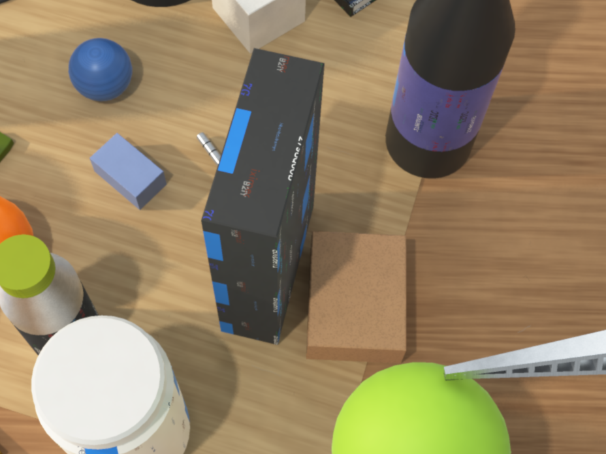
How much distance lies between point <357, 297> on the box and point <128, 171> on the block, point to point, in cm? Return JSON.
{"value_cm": 17.3}
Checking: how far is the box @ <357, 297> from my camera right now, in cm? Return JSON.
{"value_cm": 61.4}
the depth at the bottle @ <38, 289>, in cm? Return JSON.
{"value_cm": 50.9}
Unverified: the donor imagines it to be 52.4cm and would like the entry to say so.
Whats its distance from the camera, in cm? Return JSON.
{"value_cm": 50.9}
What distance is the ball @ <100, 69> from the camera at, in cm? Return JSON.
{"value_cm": 66.3}
